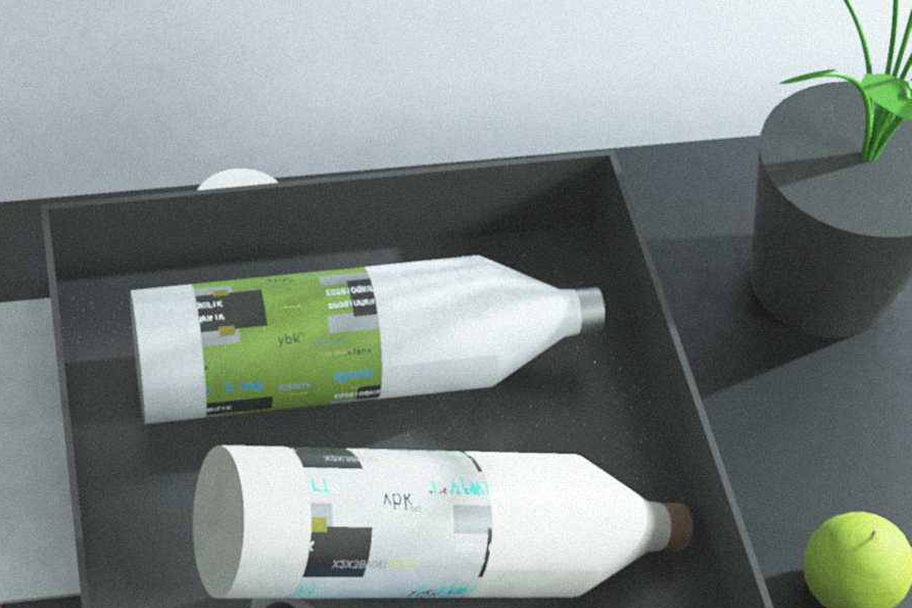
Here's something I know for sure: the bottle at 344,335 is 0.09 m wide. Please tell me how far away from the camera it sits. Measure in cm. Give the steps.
Real span = 9.0 cm, as given
Opposite edges: (362, 267), (376, 398)
Apparent span = √((376 − 362)² + (398 − 267)²) = 132 px
Focal length ≈ 1940 px
Depth = focal length × real span / apparent span = 1940 × 9.0 / 132 = 132.3 cm
